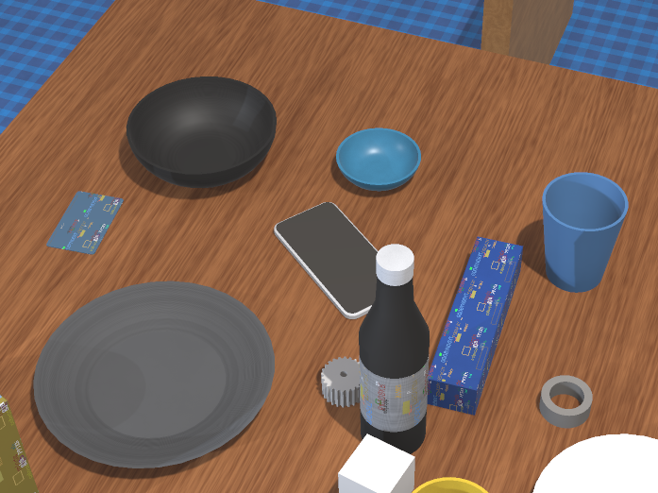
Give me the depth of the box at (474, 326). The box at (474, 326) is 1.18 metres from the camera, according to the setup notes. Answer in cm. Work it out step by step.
Depth = 118.0 cm (from the question)
So the depth is 118.0 cm.
